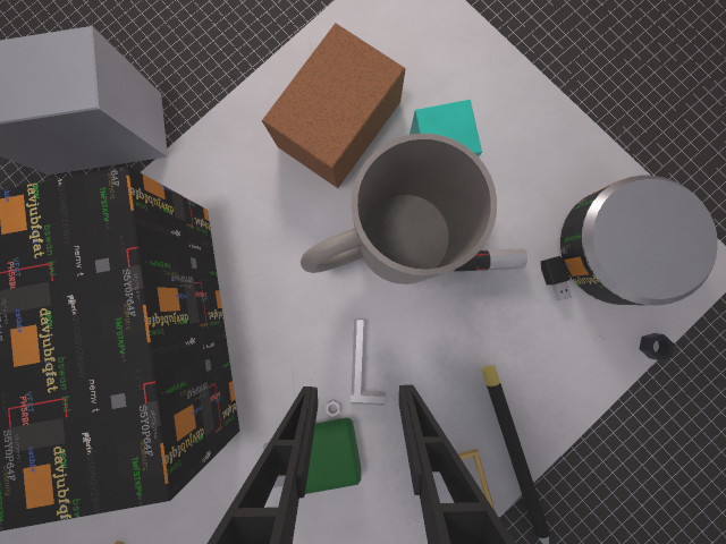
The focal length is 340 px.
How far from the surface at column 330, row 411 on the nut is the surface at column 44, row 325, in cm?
That's roughly 16.9 cm.
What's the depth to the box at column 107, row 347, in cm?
16.4 cm, roughly.
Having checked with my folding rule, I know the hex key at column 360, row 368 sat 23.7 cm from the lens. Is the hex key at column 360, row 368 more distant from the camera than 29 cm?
no
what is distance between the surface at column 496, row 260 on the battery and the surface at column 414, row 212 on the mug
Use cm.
Straight line: 6.7 cm.
